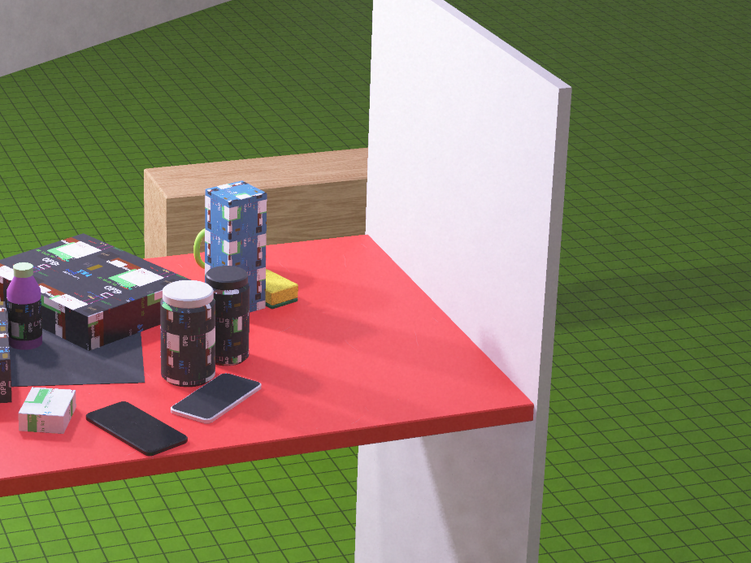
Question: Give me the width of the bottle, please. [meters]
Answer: Approx. 0.05 m

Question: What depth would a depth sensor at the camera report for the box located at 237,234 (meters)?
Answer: Approx. 3.28 m

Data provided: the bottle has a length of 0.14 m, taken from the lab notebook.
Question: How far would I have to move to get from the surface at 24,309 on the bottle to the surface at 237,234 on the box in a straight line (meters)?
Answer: Approx. 0.37 m

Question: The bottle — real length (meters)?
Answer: 0.14 m

